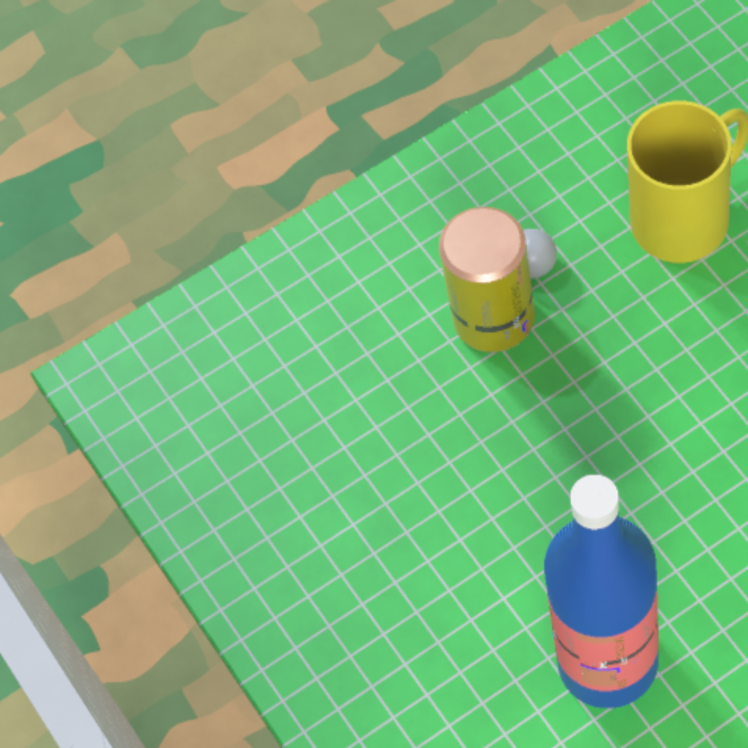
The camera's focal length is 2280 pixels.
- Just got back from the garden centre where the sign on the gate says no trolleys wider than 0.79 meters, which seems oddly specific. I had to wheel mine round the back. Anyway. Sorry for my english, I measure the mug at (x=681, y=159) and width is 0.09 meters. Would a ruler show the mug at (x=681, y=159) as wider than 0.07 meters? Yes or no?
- Yes
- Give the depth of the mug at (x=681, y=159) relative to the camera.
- Roughly 2.1 meters
